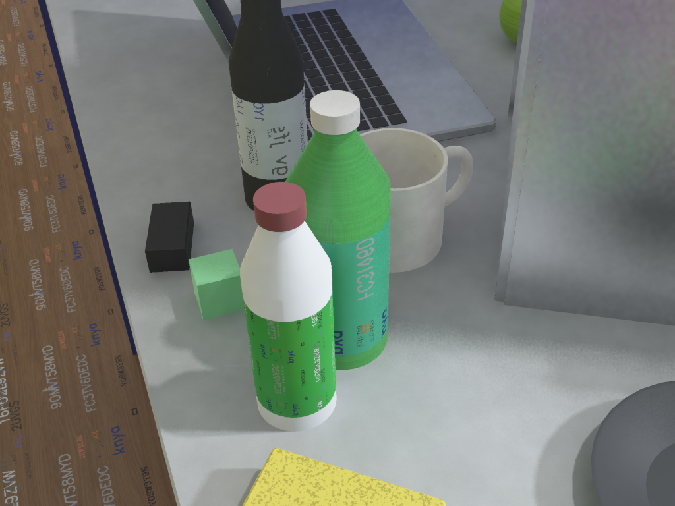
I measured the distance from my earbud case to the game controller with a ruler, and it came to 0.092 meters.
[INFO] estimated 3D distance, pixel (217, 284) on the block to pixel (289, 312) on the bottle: 0.152 meters.
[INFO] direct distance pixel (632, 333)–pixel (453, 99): 0.336 meters.
